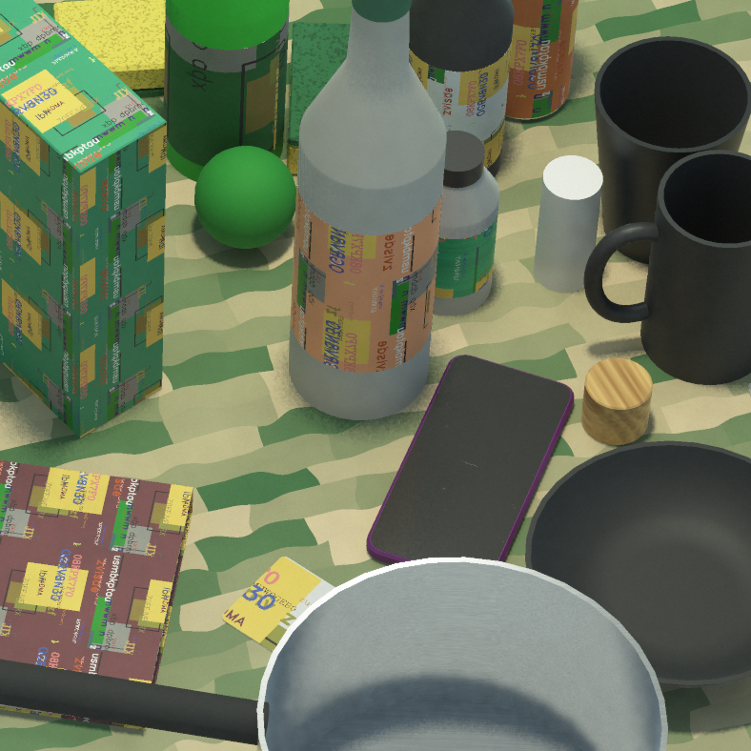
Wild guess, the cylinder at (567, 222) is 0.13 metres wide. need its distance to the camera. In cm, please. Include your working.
True size ≈ 3.2 cm
Edge pixels: (538, 220), (596, 227)
Size in pixels = √((596 - 538)² + (227 - 220)²) = 58 px
Focal length ≈ 5170 px
Distance = focal length × true size / size in pixels = 5170 × 3.2 / 58 = 285.2 cm
